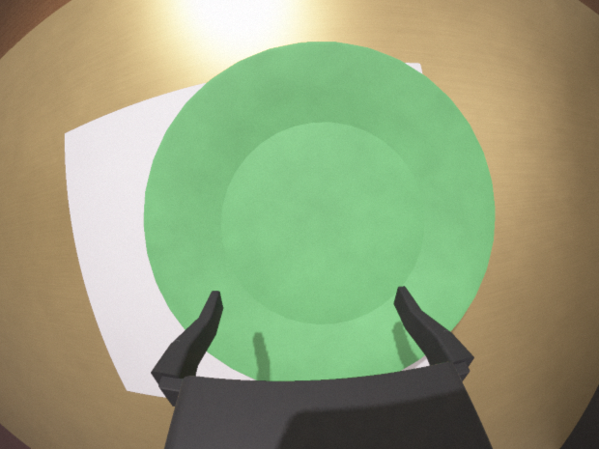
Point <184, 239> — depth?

I'd say 6.6 inches.

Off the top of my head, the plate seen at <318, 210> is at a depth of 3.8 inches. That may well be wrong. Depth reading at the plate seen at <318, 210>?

Somewhere near 6.8 inches.

